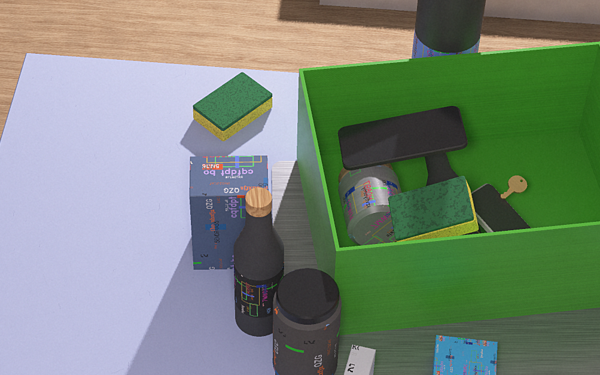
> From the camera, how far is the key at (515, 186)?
around 1.91 m
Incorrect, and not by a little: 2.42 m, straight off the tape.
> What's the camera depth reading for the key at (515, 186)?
2.42 m
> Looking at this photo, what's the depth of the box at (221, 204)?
around 2.26 m
